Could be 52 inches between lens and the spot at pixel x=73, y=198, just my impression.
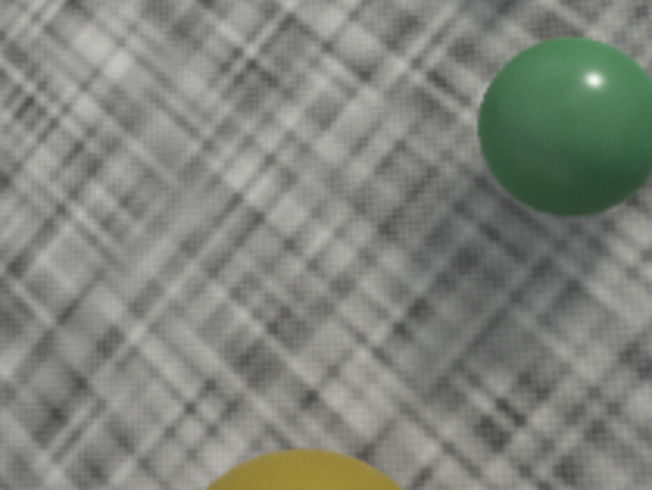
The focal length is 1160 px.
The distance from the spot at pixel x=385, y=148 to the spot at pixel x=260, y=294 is 2.1 inches.
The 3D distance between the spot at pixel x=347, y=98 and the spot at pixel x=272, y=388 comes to 3.2 inches.
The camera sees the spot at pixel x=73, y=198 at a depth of 13.2 inches.
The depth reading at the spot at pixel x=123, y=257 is 13 inches.
